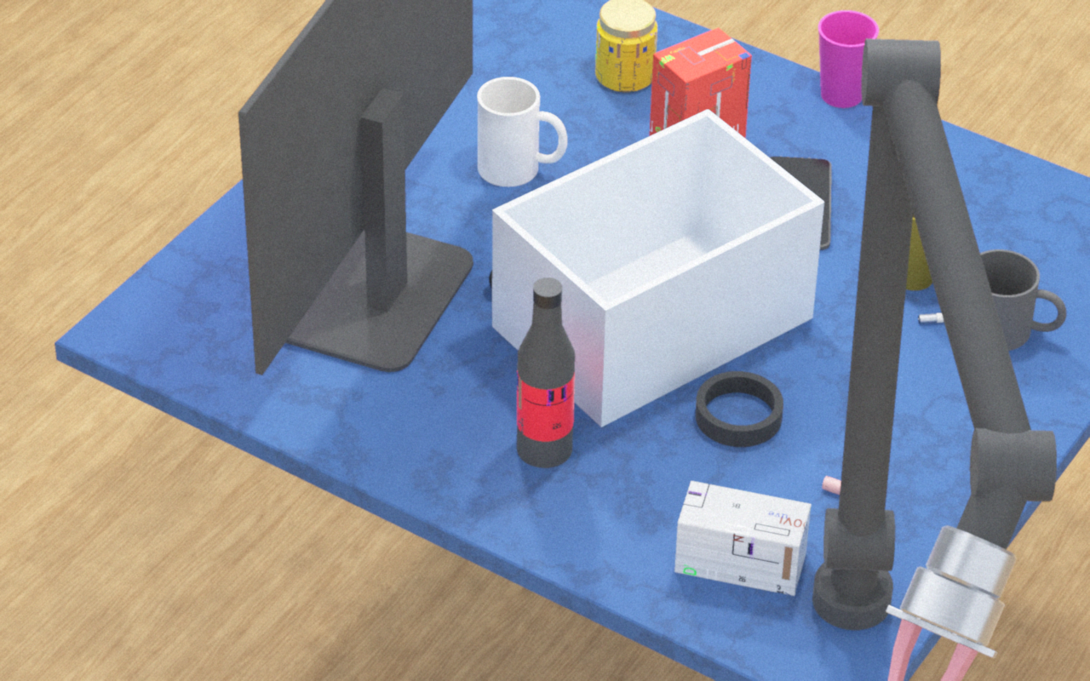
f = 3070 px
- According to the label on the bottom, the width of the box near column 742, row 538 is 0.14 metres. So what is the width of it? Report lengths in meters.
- 0.14 metres
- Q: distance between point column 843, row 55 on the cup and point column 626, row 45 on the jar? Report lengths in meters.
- 0.28 metres
